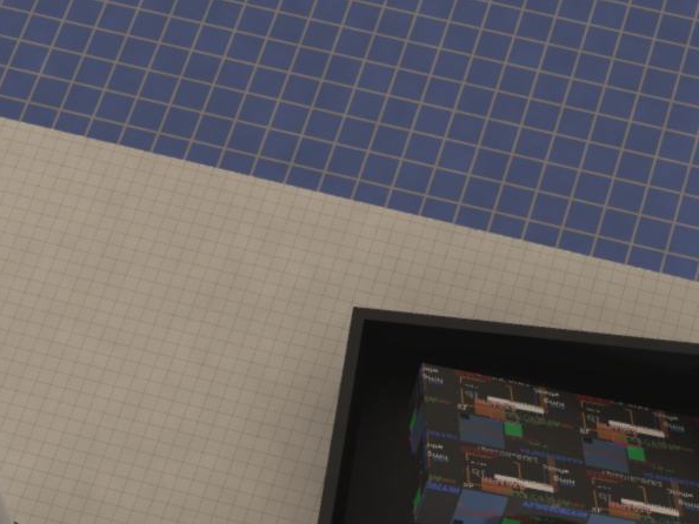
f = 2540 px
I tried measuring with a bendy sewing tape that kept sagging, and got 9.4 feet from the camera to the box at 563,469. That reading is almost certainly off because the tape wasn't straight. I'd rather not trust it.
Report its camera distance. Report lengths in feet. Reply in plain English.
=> The depth of the box at 563,469 is 8.1 feet.
